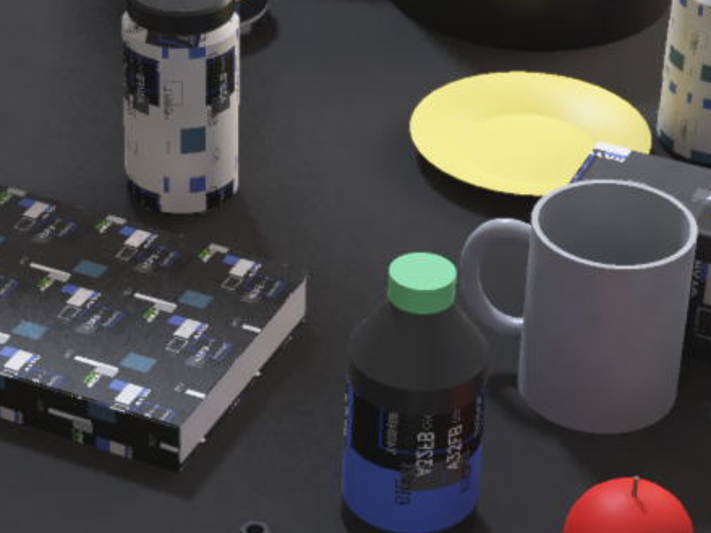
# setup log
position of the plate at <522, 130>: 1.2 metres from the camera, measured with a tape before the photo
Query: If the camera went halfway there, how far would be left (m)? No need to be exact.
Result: 0.6 metres.
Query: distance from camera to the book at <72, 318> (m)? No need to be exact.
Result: 1.02 metres.
